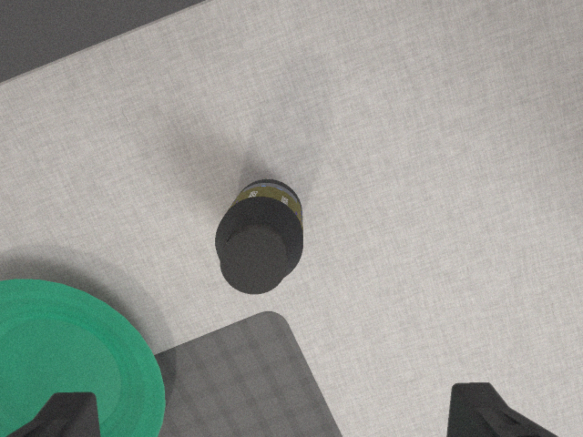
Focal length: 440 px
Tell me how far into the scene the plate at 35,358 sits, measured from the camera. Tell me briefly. Approximately 31.1 centimetres.
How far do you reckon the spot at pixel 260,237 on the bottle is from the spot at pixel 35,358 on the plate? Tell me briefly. Roughly 22.3 centimetres.
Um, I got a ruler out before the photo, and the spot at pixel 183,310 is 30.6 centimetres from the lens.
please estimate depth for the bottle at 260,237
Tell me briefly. 19.2 centimetres from the camera.
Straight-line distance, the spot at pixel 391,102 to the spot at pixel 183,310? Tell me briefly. I get 19.6 centimetres.
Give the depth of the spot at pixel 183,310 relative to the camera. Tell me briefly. It's 30.6 centimetres away.
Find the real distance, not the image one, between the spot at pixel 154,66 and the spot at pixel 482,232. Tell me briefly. I get 23.4 centimetres.
